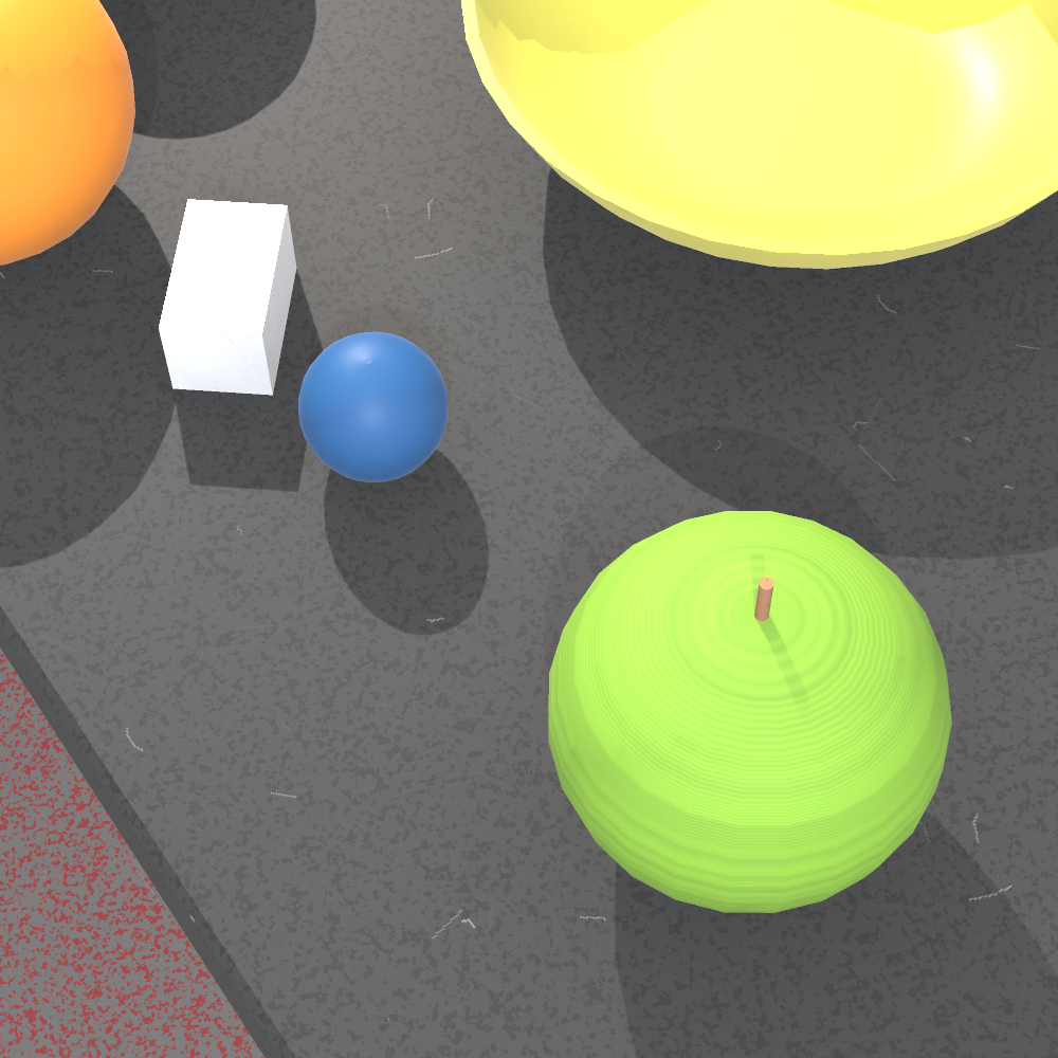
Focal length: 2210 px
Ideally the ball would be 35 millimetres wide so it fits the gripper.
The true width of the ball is 31 millimetres.
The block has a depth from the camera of 476 millimetres.
